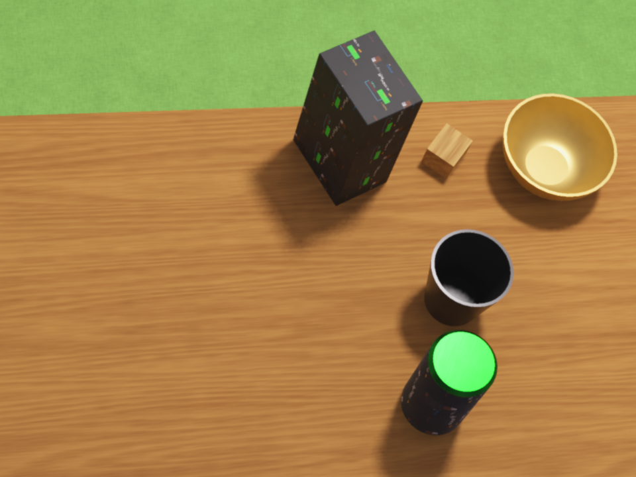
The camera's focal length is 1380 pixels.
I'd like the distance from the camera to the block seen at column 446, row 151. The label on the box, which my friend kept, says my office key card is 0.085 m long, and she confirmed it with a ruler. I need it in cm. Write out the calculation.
Real span ≈ 5.0 cm
Edges: (433, 170), (459, 131)
Apparent span = √((459 − 433)² + (170 − 131)²) = 47 px
Distance from the camera = focal length × real span / apparent span = 1380 × 5.0 / 47 = 146.8 cm
